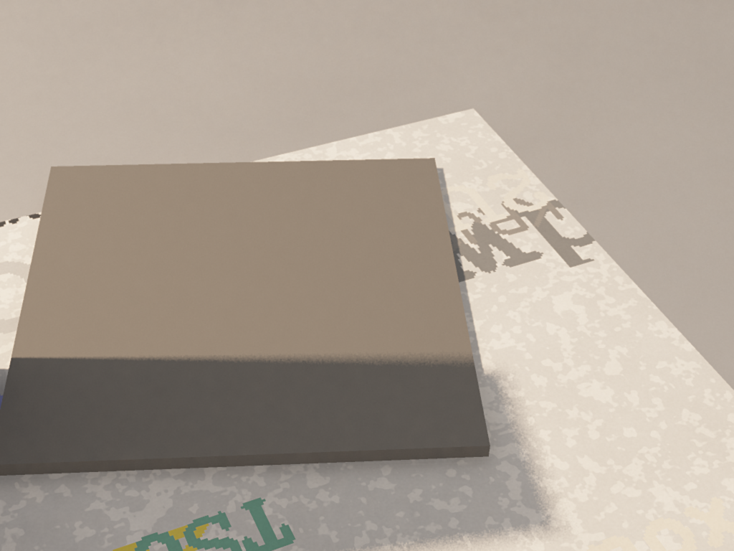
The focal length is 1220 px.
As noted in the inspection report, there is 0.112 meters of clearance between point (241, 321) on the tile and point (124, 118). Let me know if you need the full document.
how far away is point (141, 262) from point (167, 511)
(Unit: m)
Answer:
0.083 meters
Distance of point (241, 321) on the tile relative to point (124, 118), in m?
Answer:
0.112 meters
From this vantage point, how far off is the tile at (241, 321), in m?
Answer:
0.317 meters
